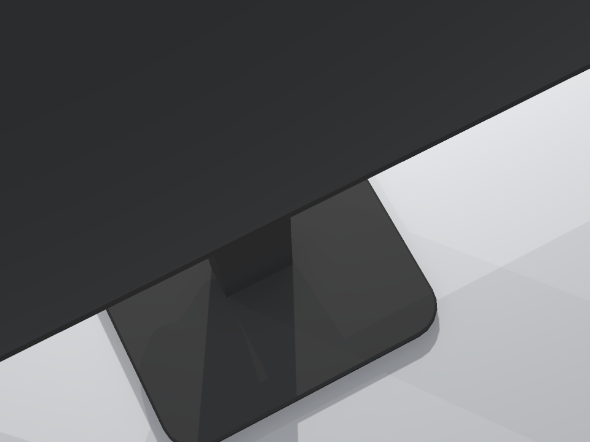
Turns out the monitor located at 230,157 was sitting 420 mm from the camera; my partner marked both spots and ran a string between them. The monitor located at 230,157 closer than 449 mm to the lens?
Yes

